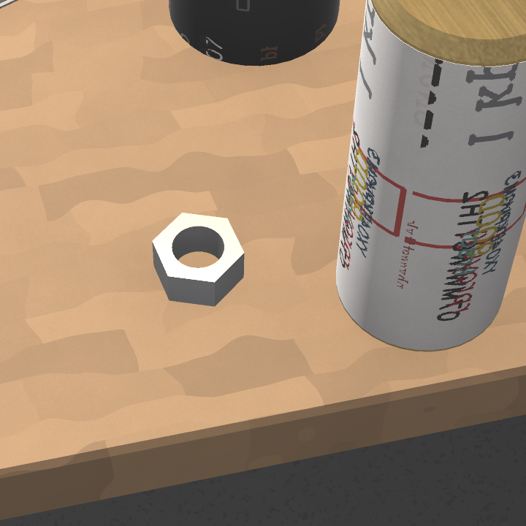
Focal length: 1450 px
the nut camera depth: 47 centimetres
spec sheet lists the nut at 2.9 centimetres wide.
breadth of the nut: 2.9 centimetres
